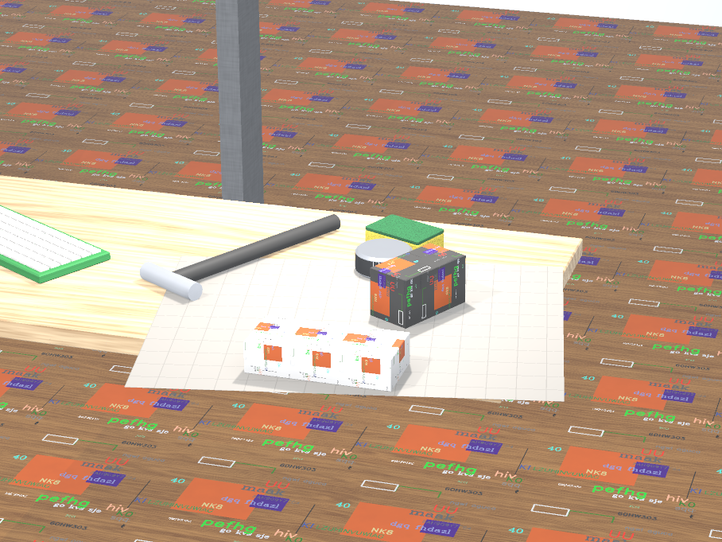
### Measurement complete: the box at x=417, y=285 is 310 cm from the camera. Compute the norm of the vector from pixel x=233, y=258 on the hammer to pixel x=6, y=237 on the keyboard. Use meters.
0.39 m

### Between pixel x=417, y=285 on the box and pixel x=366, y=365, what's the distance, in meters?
0.24 m

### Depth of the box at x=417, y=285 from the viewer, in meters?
3.1 m

